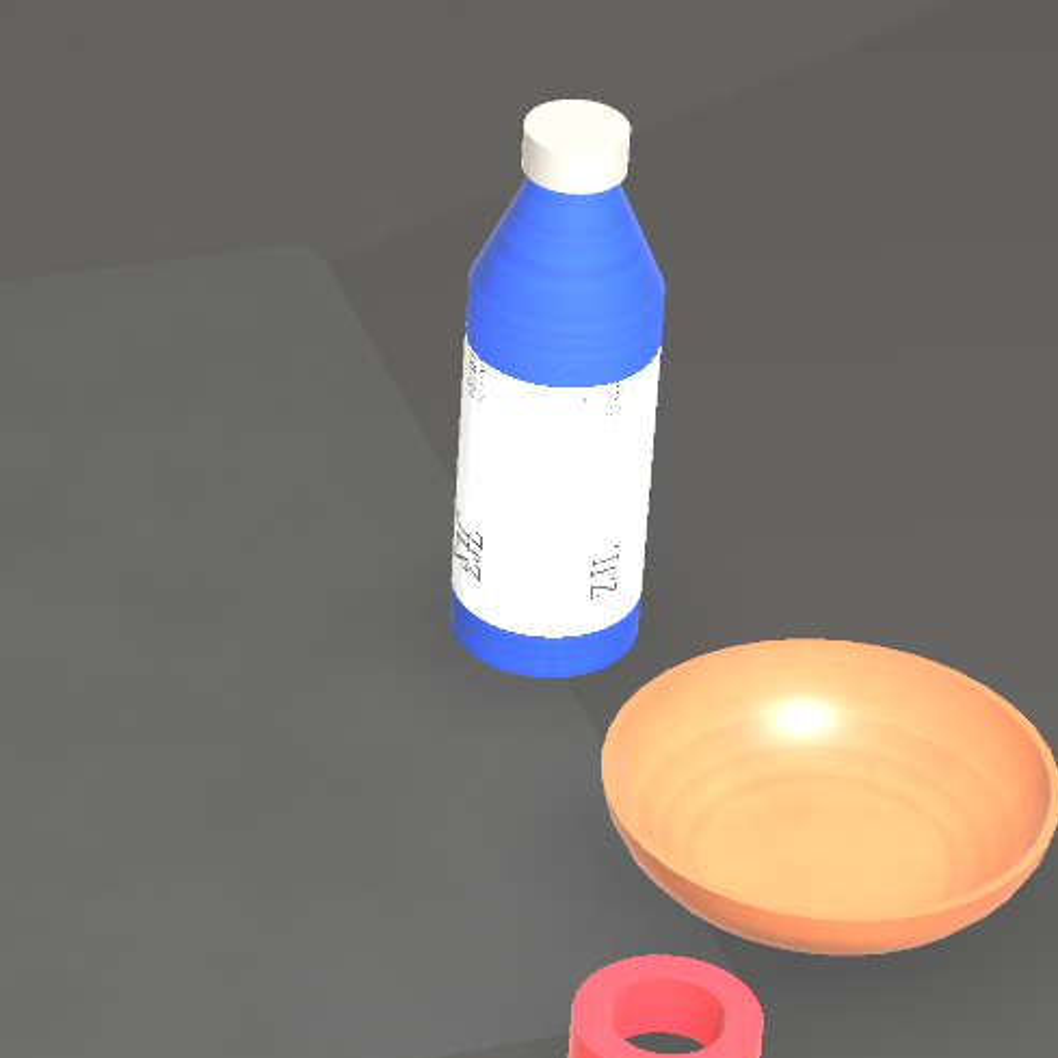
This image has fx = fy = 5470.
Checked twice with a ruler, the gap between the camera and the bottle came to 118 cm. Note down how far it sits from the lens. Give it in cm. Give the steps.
Distance ~ 118.0 cm (given)
There's nothing to calculate: the depth is 118.0 cm.
